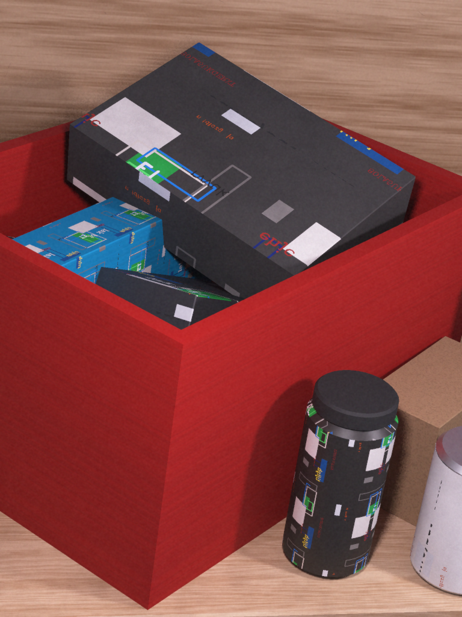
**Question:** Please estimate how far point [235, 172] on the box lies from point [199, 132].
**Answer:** 5.3 cm.

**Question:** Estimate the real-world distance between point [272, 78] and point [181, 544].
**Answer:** 70 cm.

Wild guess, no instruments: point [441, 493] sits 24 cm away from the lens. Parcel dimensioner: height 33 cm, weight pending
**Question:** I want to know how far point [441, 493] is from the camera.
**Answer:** 110 cm.

